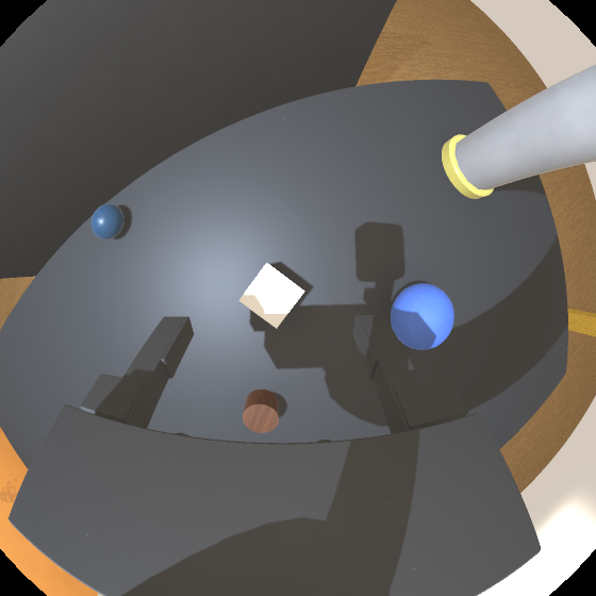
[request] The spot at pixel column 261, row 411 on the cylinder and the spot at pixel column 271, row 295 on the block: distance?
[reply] 11.6 cm
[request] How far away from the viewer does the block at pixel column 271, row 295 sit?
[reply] 20.1 cm
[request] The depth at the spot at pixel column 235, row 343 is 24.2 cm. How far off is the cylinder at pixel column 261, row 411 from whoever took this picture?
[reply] 21.9 cm
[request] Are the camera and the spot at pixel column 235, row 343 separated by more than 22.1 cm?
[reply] yes
